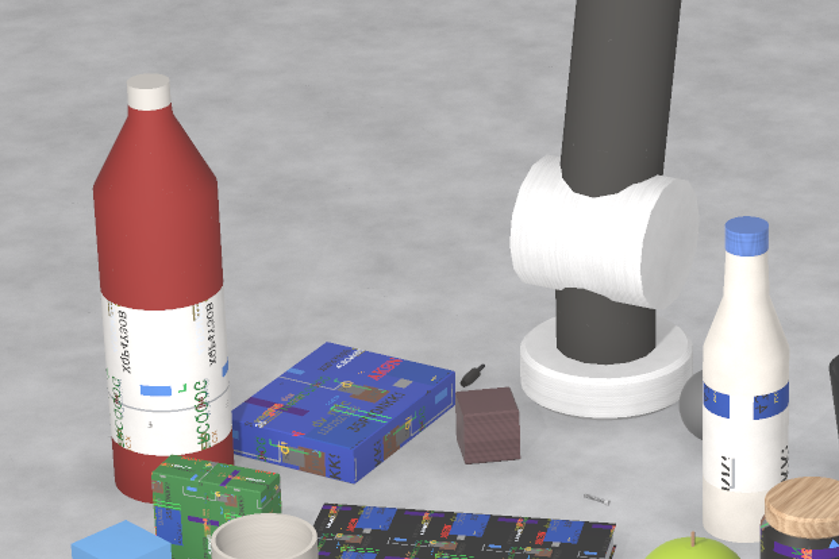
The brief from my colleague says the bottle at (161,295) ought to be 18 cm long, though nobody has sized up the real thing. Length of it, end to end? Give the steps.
Depth ~ 273.1 cm
Edges: (146, 73), (174, 454)
Size in the image = sqrt((174 - 146)**2 + (454 - 73)**2) = 382 px
Focal length ~ 3870 px
Physical size = depth * size in the image / focal length = 273.1 * 382 / 3870 = 27.0 cm
